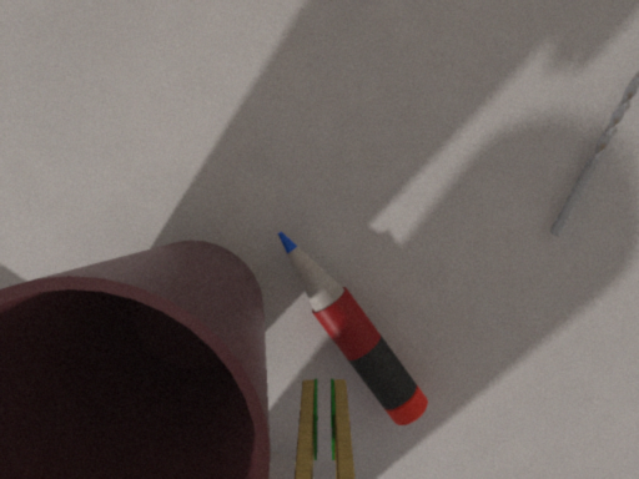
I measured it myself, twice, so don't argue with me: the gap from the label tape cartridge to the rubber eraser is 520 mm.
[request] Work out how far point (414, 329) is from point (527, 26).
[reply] Straight line: 132 mm.
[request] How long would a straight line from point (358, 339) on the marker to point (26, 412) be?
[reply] Roughly 118 mm.
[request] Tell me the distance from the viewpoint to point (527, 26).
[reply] Depth: 209 mm.
